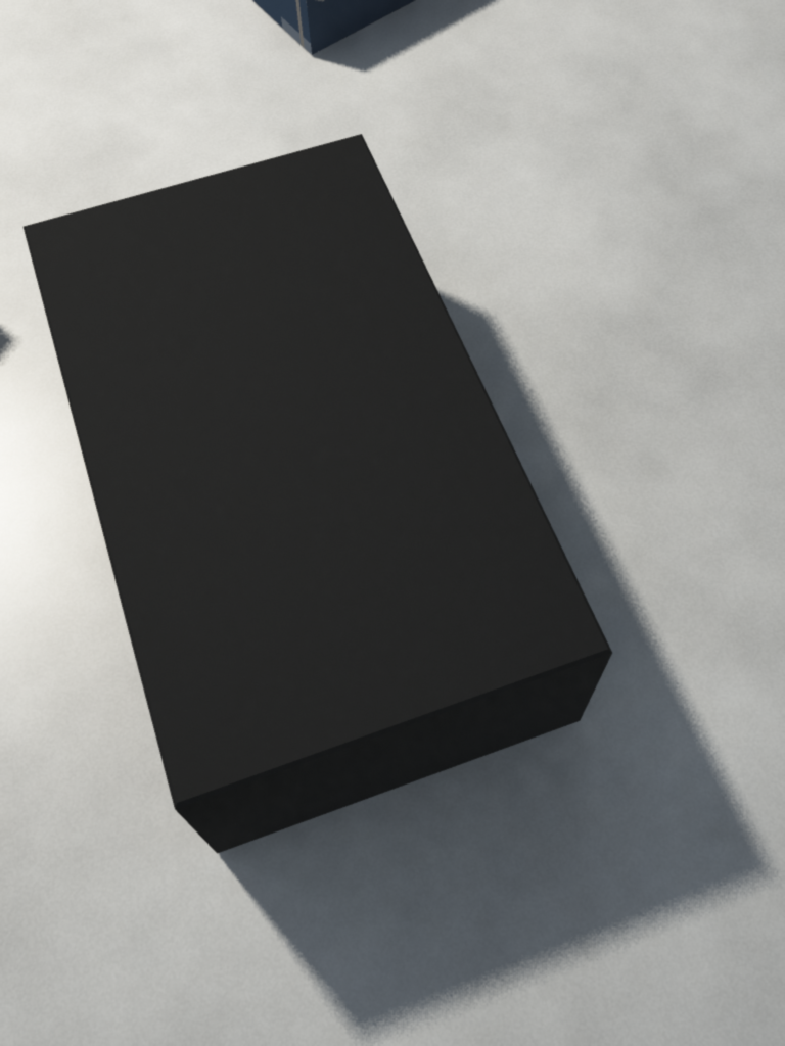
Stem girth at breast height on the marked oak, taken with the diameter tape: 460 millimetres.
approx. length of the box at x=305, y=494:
160 millimetres
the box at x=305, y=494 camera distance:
228 millimetres
